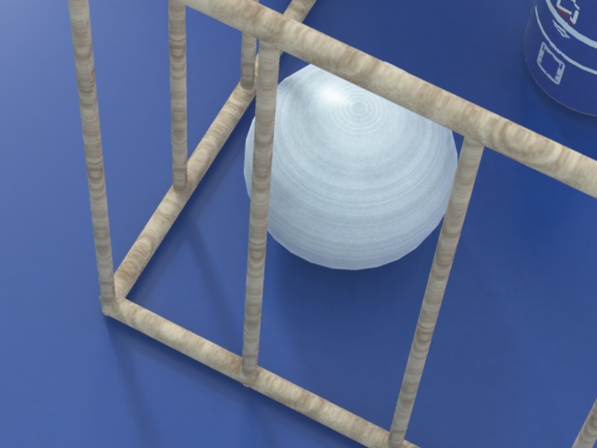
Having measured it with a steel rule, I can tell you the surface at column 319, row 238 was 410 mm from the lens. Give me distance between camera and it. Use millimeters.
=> 410 mm.
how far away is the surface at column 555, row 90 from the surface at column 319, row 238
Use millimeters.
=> 87 mm.
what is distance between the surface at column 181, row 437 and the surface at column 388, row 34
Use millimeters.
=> 124 mm.
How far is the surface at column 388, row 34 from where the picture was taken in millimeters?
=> 474 mm.
